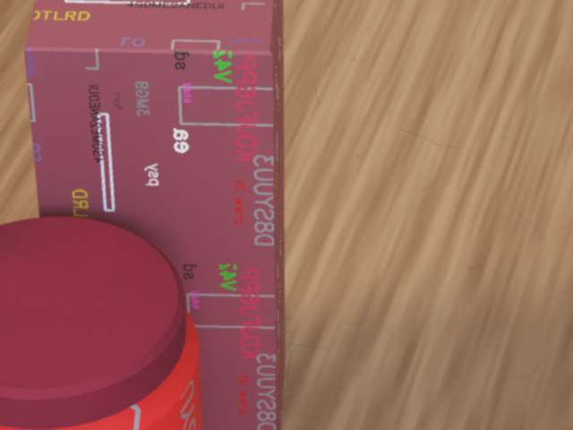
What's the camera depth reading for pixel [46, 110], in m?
0.651 m
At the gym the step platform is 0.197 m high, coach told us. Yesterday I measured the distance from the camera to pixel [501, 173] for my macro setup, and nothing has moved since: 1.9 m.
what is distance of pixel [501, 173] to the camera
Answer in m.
1.9 m
